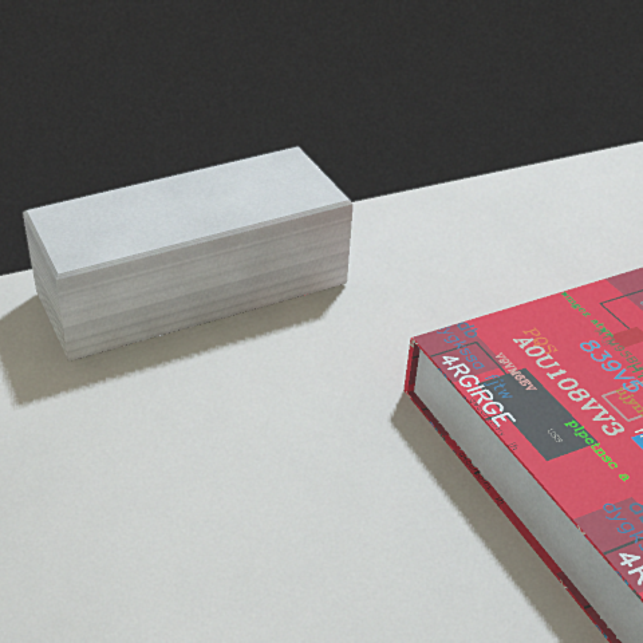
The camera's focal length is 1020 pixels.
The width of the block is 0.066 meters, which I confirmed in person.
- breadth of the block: 0.066 meters
